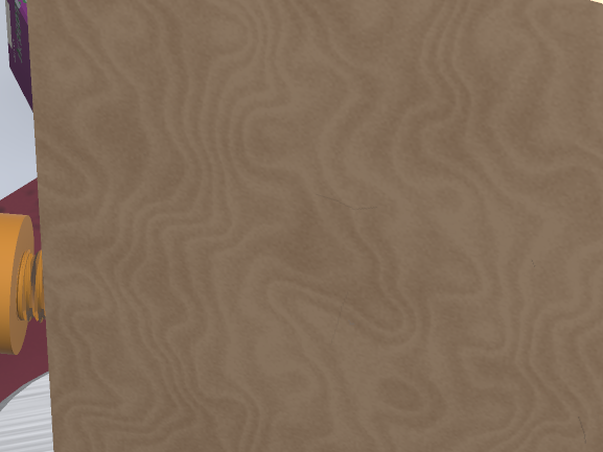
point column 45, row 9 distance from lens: 37 cm
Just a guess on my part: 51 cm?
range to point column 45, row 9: 37 cm
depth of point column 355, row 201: 37 cm
